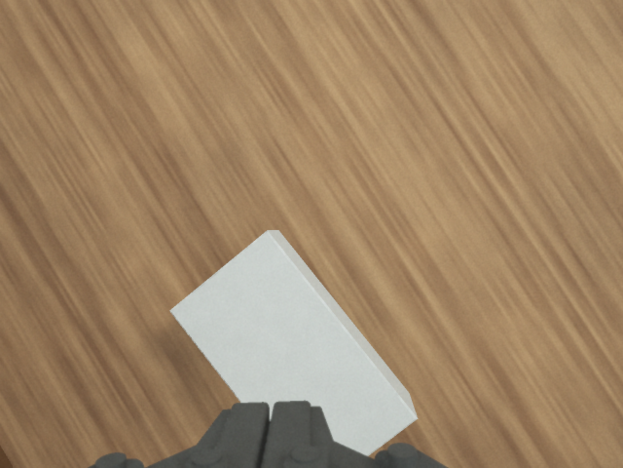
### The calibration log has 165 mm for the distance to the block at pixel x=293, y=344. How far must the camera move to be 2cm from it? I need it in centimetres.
14.5

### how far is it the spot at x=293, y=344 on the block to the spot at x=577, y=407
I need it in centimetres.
11.8

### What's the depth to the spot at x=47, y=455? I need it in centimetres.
20.3

